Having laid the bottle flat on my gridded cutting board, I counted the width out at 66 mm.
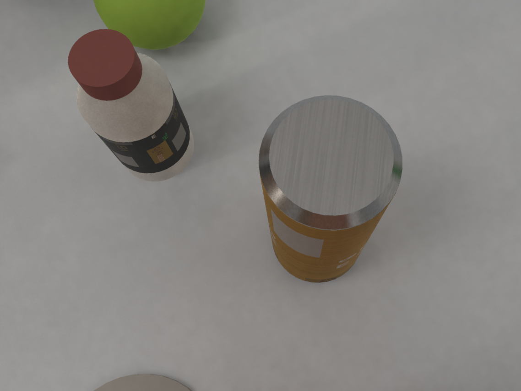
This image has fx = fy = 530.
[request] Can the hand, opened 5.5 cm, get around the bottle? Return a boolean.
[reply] False
